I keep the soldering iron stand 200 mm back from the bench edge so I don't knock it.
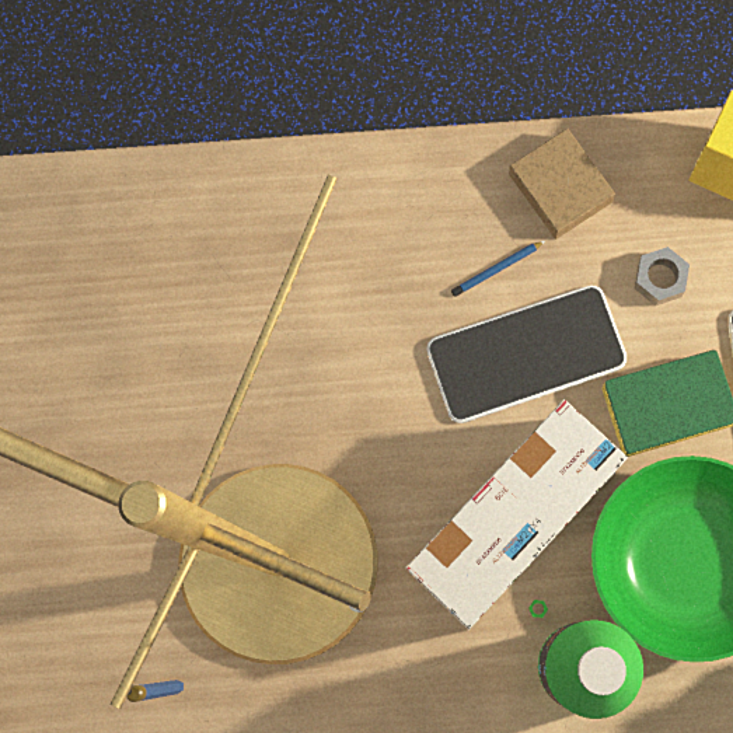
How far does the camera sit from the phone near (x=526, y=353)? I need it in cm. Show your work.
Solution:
Actual size ≈ 14.6 cm
Edge pixels: (439, 383), (614, 324)
Size in the image = √((614 − 439)² + (383 − 324)²) = 185 px
Focal length ≈ 1440 px
Distance = focal length × actual size ÷ size in the image = 1440 × 14.6 ÷ 185 = 113.6 cm
